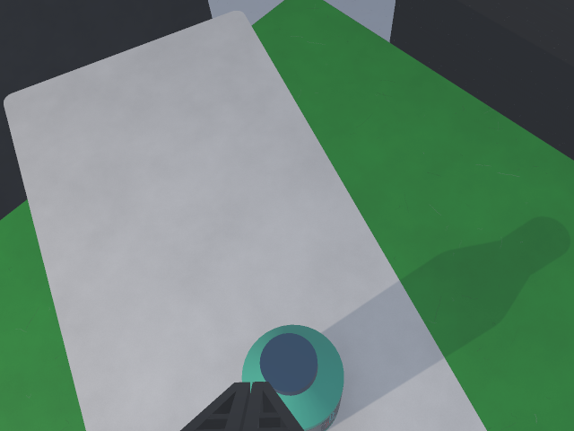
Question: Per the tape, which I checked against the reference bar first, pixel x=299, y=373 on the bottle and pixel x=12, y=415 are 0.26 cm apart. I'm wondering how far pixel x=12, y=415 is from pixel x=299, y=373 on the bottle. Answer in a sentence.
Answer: Roughly 0.256 meters. The 0.26 cm figure must have the wrong number or unit.

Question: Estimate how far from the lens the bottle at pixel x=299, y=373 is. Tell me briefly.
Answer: Depth: 0.273 meters.

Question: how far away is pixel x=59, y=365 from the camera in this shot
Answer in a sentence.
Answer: Its depth is about 0.413 meters.

